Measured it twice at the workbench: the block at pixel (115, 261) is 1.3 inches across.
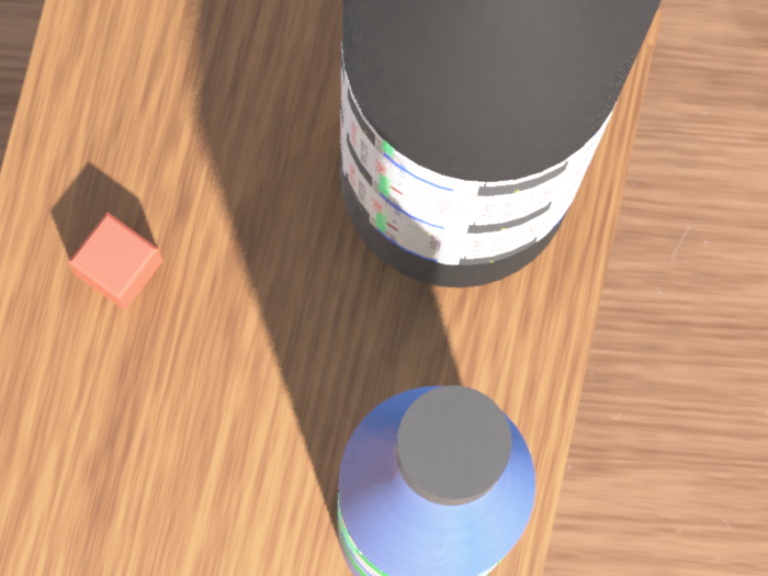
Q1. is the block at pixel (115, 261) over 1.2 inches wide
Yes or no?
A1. Yes

